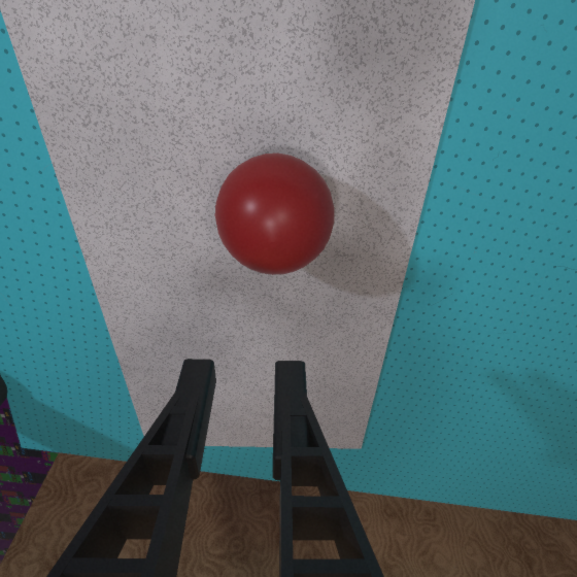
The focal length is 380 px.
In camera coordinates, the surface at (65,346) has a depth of 32.9 cm.
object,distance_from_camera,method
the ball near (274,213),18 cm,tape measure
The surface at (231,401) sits 36.2 cm from the camera.
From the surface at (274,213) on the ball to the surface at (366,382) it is 22 cm.
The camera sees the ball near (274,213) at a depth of 18 cm.
